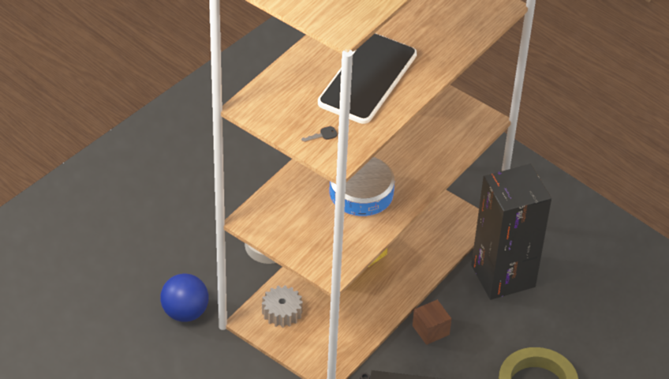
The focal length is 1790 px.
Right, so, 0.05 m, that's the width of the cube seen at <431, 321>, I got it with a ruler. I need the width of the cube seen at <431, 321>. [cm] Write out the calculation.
True size = 5.0 cm, as given
So the width is 5.0 cm.
